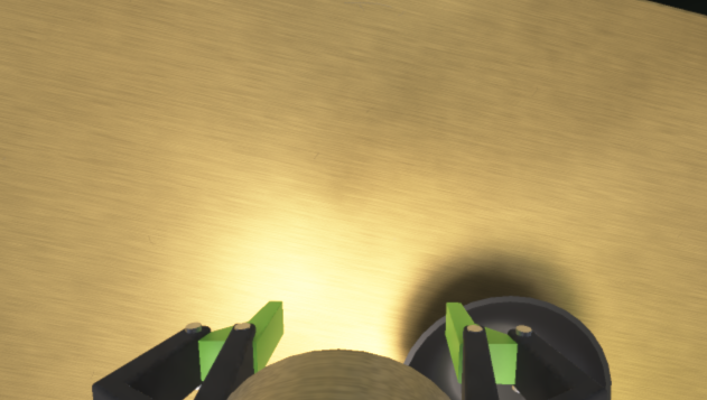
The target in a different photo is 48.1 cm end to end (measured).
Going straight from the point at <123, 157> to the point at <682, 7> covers 53.9 cm.
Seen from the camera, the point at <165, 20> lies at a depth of 22.4 cm.
